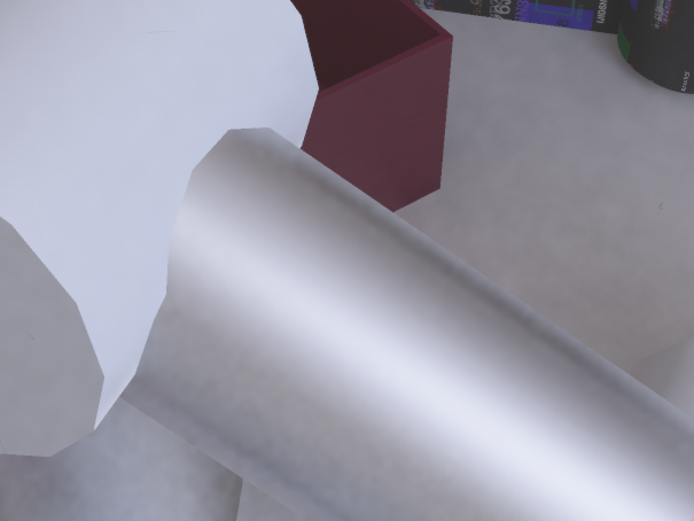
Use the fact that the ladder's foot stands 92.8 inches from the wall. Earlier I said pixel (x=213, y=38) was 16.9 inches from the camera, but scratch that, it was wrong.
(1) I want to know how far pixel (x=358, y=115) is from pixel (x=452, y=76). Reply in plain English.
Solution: Close to 5.3 inches.
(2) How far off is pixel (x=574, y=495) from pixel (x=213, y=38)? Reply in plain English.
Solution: Roughly 5.1 inches.
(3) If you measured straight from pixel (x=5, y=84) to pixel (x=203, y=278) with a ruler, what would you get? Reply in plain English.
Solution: 2.4 inches or so.
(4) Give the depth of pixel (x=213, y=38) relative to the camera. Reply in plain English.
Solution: 16.2 inches, roughly.
